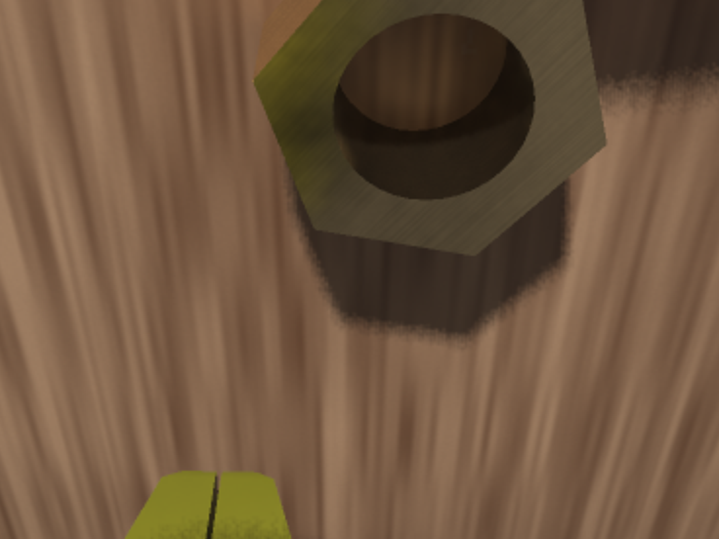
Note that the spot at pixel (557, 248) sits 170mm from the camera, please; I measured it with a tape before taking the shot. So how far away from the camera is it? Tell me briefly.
From what you told me, 170mm.
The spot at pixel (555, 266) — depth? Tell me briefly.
It's 172mm away.
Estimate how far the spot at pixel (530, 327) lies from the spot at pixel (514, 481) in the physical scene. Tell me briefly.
Straight line: 48mm.
